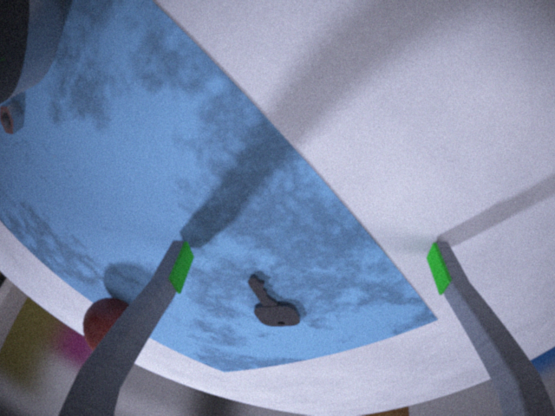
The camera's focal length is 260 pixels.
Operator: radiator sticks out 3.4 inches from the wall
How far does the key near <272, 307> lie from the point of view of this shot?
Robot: Around 4.8 inches.
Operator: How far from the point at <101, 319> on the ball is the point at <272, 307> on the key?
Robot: Around 4.1 inches.
